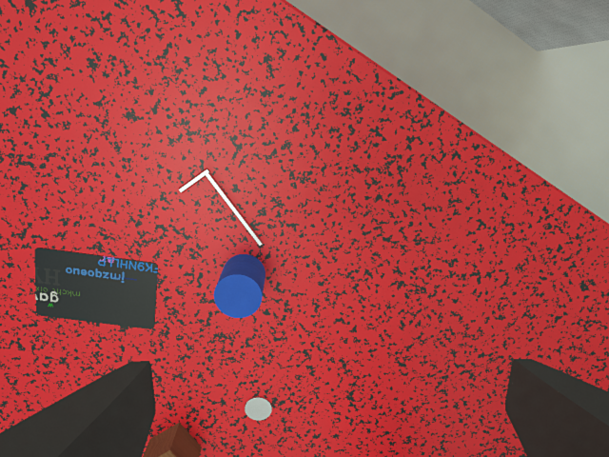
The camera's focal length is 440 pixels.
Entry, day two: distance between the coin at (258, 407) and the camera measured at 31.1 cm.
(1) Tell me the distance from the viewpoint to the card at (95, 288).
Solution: 28.2 cm
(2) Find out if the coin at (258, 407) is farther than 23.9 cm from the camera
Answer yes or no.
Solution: yes
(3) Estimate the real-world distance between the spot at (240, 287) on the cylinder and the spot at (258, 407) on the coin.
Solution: 11.1 cm
